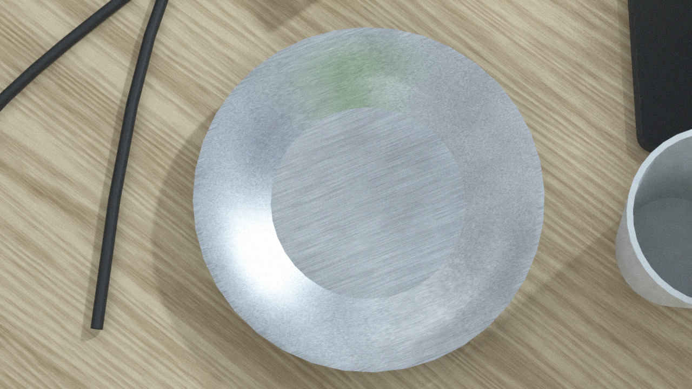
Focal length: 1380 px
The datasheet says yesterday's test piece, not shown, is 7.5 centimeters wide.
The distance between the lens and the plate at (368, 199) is 75 centimeters.
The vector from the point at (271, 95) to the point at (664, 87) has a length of 21.6 centimeters.
